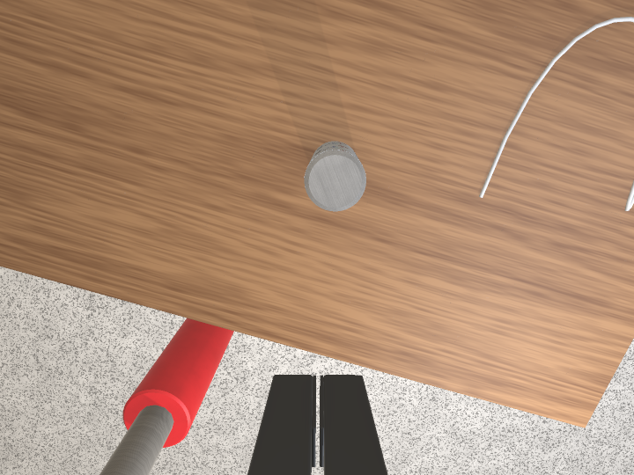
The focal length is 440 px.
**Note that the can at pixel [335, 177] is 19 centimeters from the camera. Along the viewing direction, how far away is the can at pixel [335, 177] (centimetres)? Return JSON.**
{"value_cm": 19}

